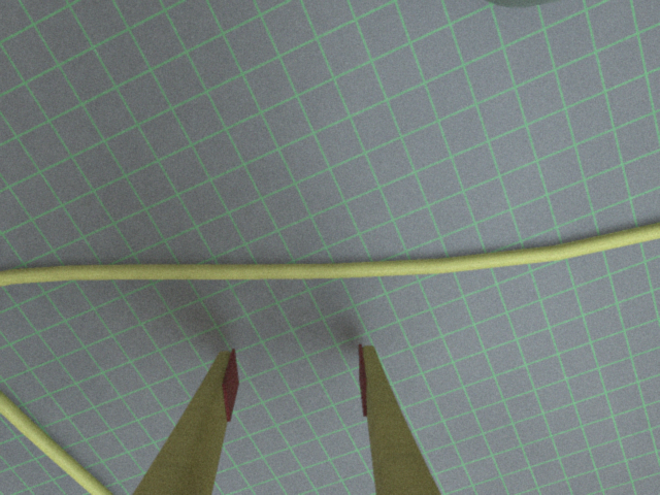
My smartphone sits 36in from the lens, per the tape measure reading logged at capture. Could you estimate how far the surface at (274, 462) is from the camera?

about 7in

